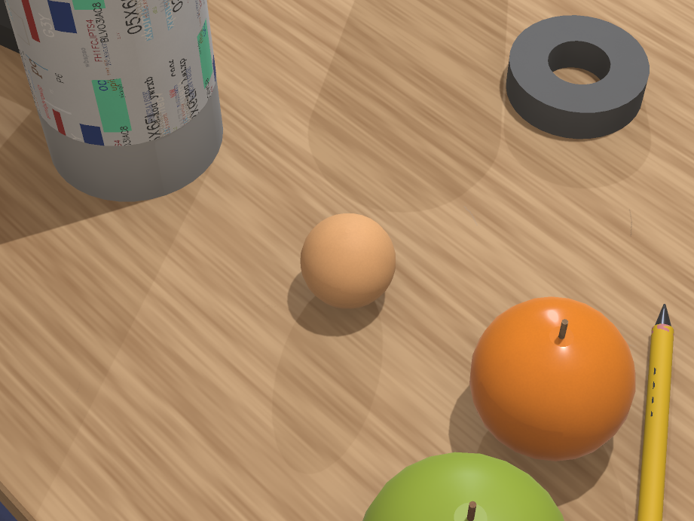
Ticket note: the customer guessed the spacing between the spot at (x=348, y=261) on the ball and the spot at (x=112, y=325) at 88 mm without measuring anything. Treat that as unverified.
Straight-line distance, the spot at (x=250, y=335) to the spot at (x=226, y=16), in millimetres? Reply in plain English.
Straight line: 212 mm.
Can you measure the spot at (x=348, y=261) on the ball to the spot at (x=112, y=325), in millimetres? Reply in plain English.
roughly 114 mm
